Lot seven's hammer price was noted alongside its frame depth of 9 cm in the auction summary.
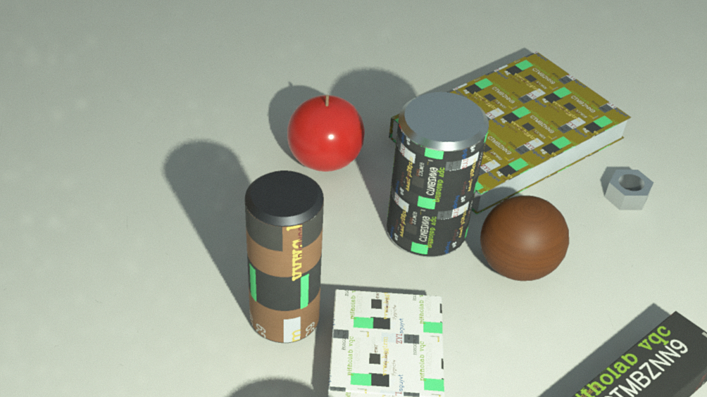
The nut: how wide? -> 3.2 cm
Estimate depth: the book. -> 84.5 cm
